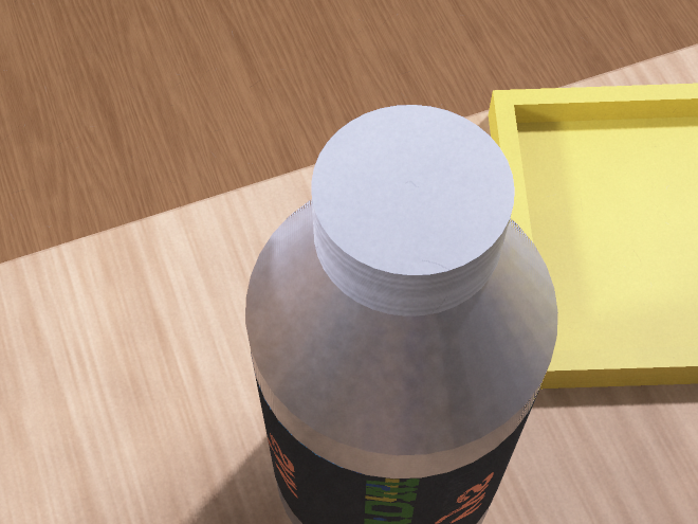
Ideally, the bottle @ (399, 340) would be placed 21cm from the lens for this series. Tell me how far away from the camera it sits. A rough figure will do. Estimated at 17cm.
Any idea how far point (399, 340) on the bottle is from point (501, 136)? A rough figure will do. I get 15cm.
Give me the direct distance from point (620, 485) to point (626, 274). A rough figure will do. It comes to 6cm.
